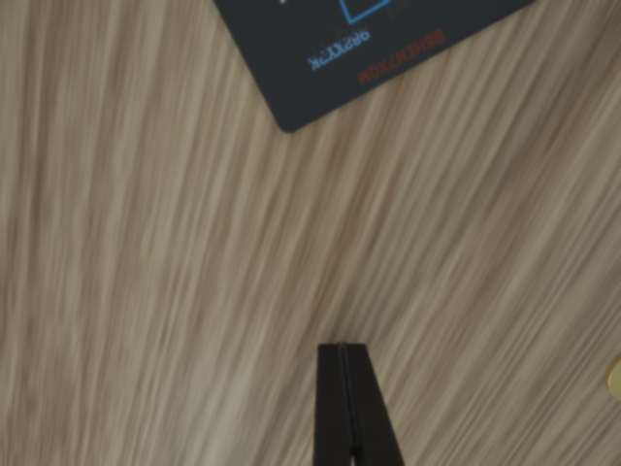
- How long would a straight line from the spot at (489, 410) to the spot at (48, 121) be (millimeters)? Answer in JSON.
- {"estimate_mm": 170}
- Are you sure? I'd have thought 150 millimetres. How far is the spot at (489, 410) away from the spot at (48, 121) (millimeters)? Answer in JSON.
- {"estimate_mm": 170}
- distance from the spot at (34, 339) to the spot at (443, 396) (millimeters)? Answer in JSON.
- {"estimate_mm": 144}
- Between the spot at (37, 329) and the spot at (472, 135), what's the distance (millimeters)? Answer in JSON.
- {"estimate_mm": 150}
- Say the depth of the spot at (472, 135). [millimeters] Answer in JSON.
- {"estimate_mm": 92}
